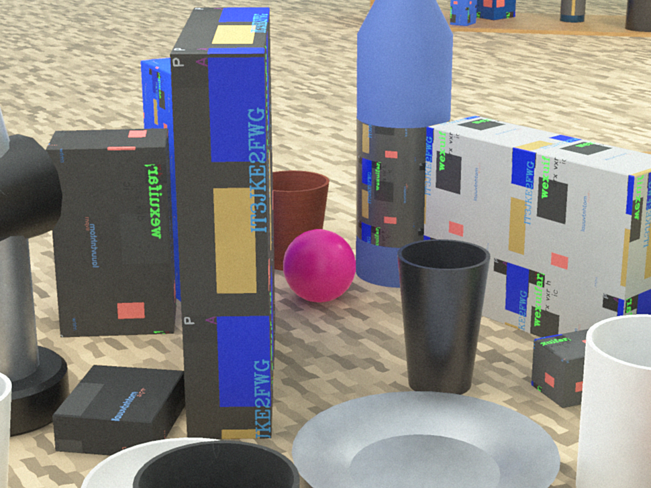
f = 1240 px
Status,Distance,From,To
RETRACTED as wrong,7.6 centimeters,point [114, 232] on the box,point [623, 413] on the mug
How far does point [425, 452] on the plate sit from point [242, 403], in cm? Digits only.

13.3

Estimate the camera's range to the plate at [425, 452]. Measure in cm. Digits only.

86

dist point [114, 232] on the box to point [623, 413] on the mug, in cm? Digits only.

46.5

